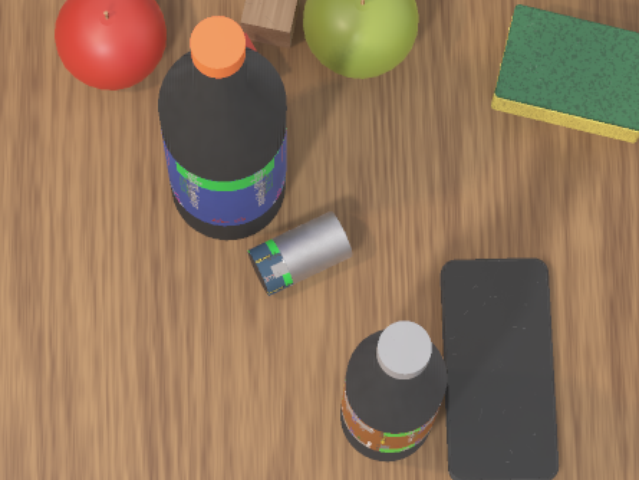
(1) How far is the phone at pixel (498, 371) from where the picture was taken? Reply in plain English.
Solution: The z-distance from the camera to the phone at pixel (498, 371) is 1.56 m.
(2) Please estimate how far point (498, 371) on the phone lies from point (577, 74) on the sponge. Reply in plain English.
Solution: A straight line from point (498, 371) on the phone to point (577, 74) on the sponge would be 0.2 m long.
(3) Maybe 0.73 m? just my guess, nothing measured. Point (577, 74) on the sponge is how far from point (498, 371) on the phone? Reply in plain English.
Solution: Taking depth into account, point (498, 371) on the phone and point (577, 74) on the sponge are 0.2 m apart.
